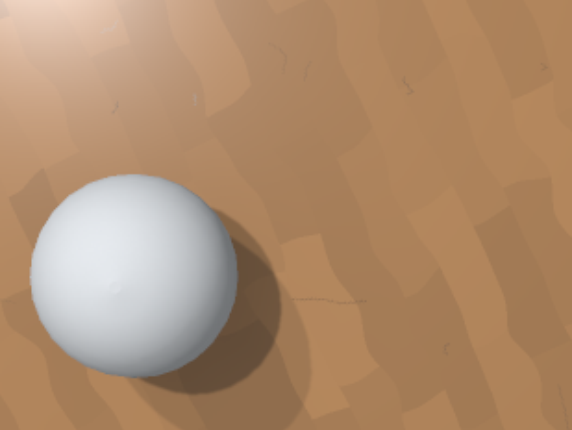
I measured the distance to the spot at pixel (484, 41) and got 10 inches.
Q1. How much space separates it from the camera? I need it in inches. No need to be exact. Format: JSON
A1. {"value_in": 10}

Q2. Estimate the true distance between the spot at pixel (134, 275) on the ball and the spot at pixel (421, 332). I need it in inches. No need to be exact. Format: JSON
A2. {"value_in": 3}

